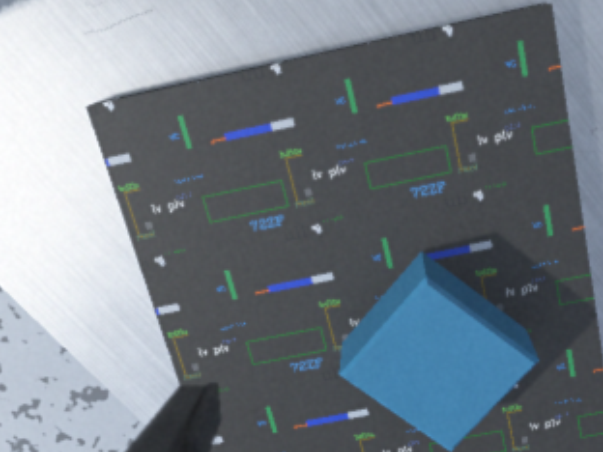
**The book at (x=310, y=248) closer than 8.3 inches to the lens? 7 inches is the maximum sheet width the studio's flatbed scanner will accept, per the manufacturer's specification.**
no

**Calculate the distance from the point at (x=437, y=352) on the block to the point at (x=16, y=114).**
about 6.9 inches

